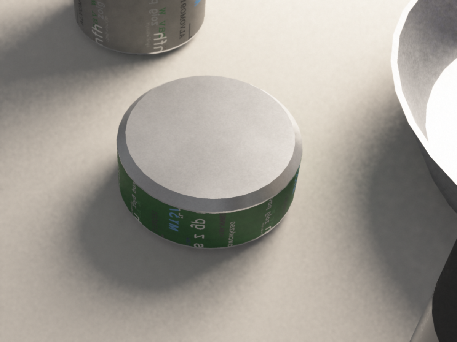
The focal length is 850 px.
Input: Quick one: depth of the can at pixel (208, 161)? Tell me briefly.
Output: The z-distance from the camera to the can at pixel (208, 161) is 37.6 cm.
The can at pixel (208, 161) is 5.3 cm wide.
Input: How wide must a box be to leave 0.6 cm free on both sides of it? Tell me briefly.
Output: That comes to 6.5 cm.
